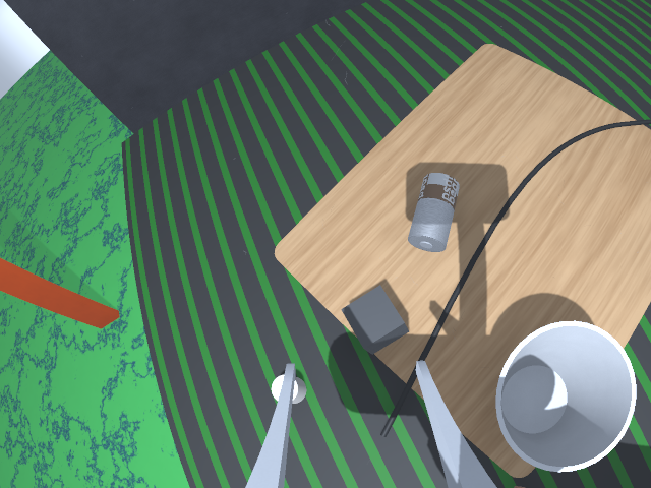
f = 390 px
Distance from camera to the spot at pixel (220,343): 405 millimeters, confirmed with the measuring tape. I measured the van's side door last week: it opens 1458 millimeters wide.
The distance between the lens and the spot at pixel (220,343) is 405 millimeters.
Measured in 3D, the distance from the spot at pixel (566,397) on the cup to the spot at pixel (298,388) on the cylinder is 241 millimeters.
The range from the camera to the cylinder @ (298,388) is 339 millimeters.
